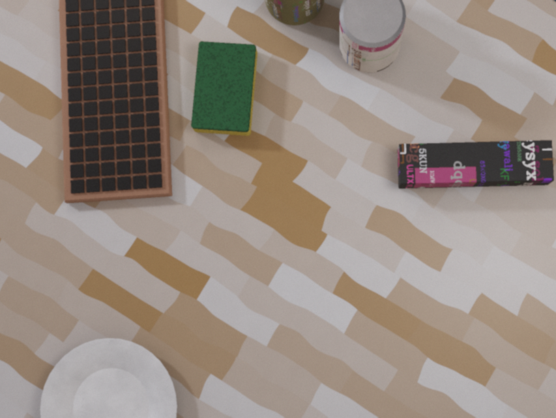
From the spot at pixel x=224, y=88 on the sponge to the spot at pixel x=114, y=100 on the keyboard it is 0.137 m.
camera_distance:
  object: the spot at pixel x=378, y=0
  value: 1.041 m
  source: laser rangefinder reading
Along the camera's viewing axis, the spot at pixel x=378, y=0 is 1.041 m out.
